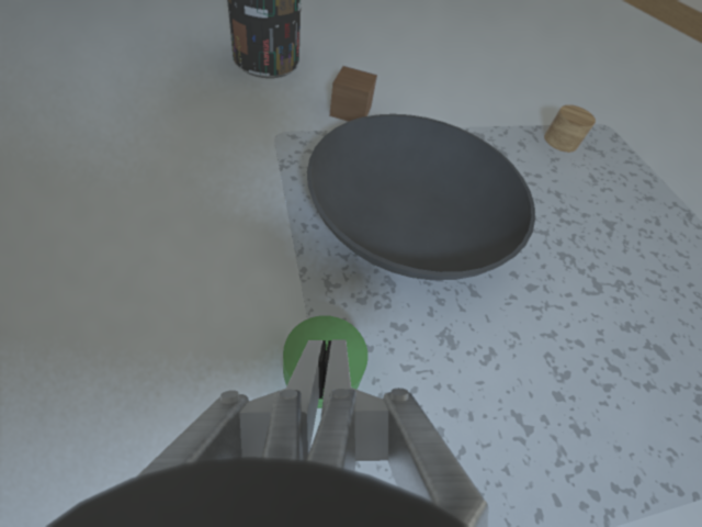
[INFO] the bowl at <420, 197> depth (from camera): 0.318 metres
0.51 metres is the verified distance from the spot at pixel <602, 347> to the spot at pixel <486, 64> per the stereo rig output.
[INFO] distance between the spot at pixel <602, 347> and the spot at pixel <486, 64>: 0.51 metres
